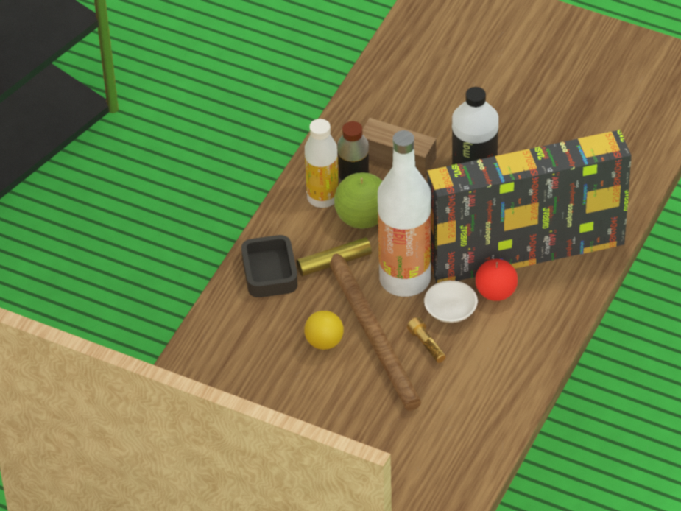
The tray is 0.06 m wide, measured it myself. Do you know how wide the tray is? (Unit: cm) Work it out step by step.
Real size = 6.0 cm, as given
Answer: 6.0 cm
